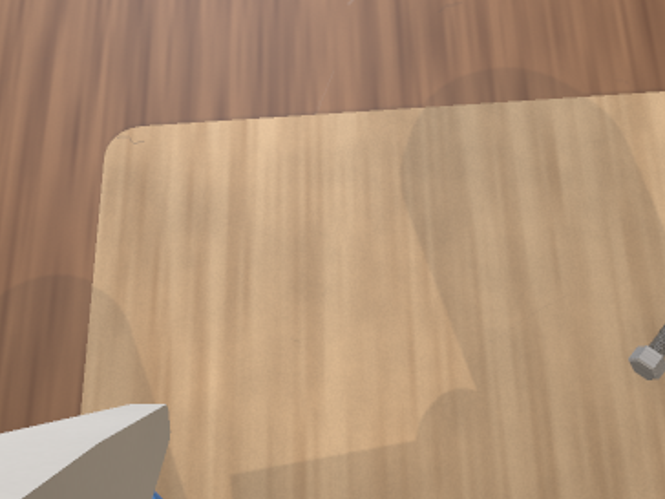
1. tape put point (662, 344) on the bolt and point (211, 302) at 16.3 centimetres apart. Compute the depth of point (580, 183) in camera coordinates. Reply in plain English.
The depth is 39.1 centimetres.
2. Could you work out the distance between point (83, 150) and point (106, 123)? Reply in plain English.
1.5 centimetres
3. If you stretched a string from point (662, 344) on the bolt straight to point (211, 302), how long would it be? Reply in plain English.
I get 16.3 centimetres.
